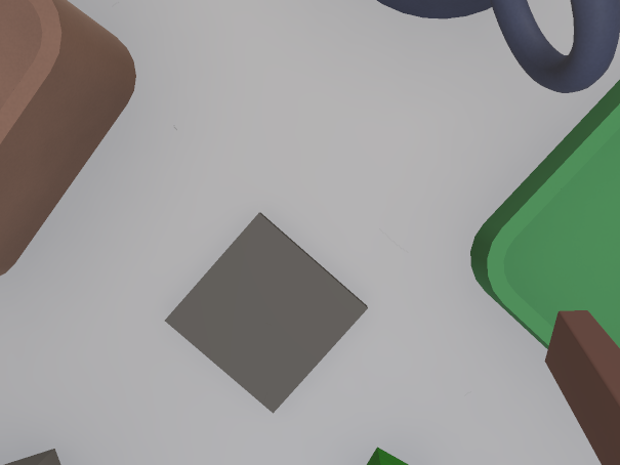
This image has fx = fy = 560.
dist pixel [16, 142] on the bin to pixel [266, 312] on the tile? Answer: Approximately 3.6 inches
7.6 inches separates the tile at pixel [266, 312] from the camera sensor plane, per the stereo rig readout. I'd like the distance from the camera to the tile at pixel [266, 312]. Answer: 7.6 inches
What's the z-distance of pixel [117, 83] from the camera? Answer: Approximately 7 inches
